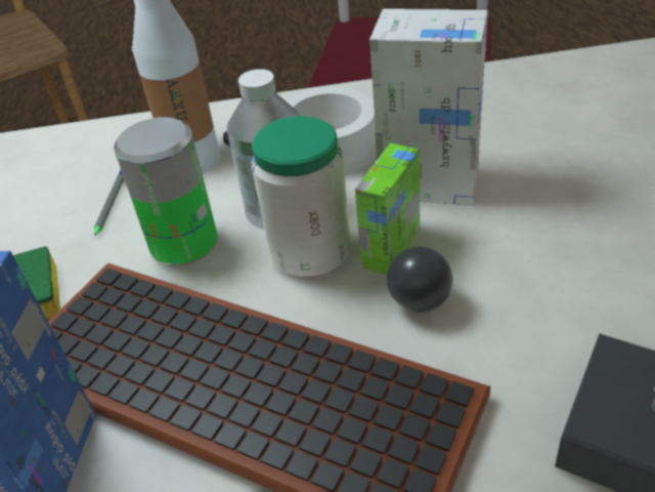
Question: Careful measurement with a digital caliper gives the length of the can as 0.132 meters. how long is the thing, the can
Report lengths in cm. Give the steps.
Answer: Real span ≈ 13.2 cm, as given
There's nothing to calculate: the length is 13.2 cm.
